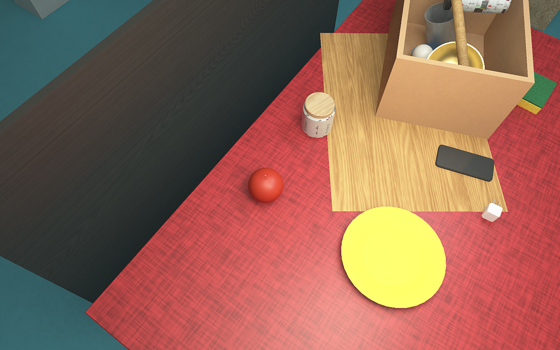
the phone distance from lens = 103.4 centimeters.
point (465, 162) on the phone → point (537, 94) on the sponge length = 31 centimeters.
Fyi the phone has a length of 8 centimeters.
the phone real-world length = 8 centimeters.
